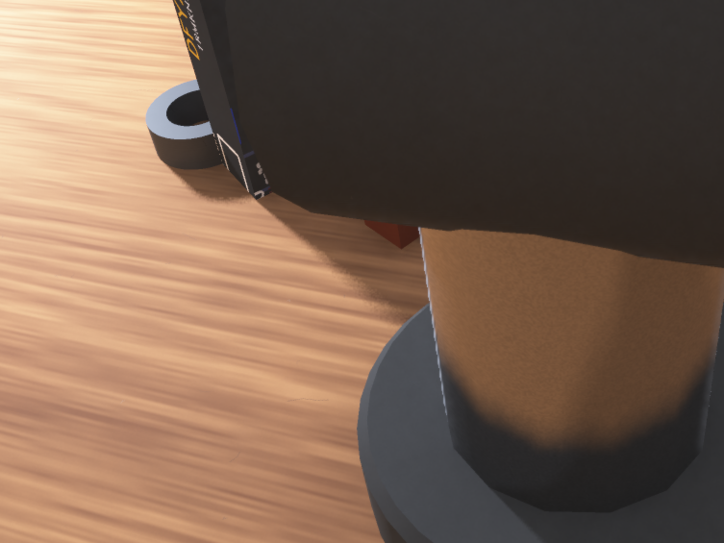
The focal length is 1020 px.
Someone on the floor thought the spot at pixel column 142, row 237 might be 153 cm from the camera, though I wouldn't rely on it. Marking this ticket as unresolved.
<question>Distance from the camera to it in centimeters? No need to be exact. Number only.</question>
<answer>48</answer>
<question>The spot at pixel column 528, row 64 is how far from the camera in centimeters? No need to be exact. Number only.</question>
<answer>19</answer>
